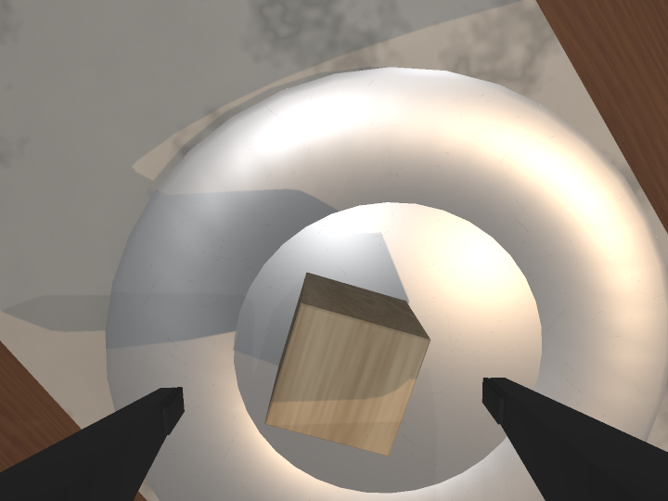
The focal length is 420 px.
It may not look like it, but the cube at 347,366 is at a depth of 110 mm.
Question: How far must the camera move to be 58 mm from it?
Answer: 52 mm

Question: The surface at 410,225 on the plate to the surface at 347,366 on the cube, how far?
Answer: Roughly 53 mm

